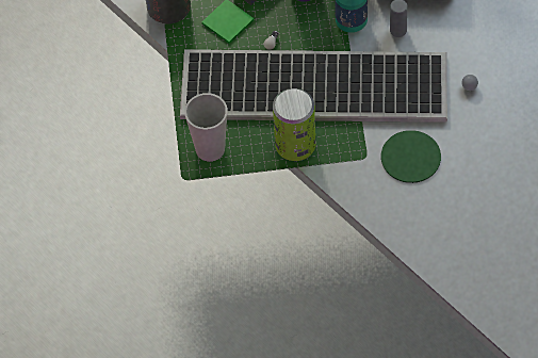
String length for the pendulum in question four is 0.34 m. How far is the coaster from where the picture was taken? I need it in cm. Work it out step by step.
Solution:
Actual size ≈ 9.4 cm
Endpoints: (381, 156), (440, 156)
Size in pixels = 440 − 381 = 59 px
Focal length ≈ 2230 px
Depth = focal length × actual size ÷ size in pixels = 2230 × 9.4 ÷ 59 = 355.3 cm
